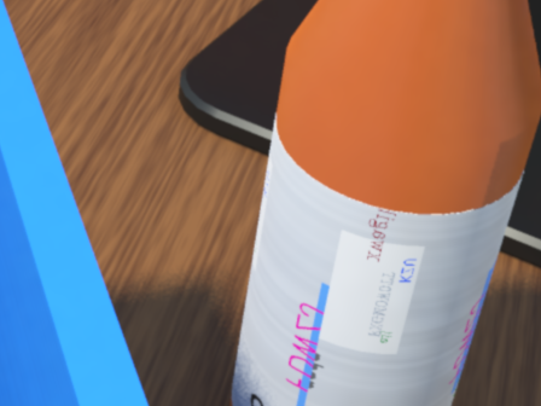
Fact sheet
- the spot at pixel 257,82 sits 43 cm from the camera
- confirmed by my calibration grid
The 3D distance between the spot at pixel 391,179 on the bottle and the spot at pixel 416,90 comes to 1.8 cm.
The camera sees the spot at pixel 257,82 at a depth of 43 cm.
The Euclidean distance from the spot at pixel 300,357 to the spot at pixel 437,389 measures 3.2 cm.
